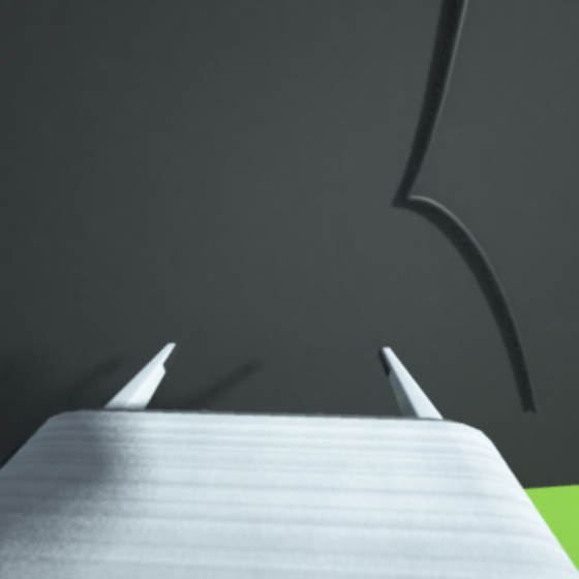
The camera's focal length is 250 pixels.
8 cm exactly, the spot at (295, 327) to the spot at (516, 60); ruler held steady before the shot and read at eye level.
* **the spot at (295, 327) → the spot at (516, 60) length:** 8 cm
